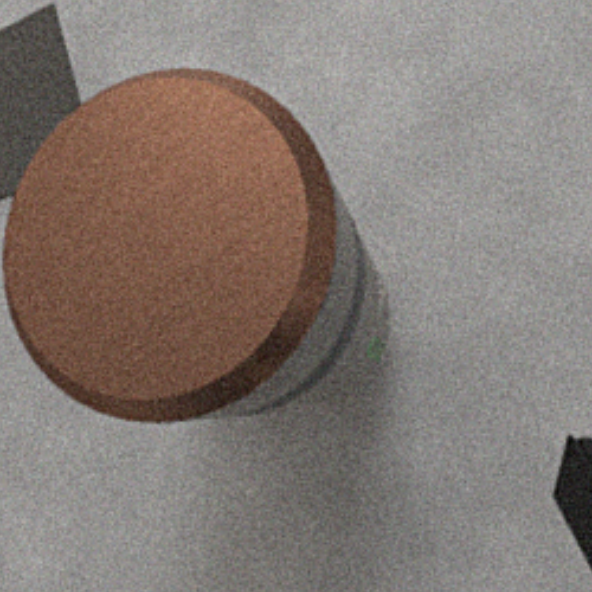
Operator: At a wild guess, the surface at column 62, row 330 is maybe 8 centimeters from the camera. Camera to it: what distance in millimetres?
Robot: 108
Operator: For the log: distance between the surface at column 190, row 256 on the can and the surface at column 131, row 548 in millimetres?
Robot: 163
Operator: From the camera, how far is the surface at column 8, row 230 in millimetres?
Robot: 114
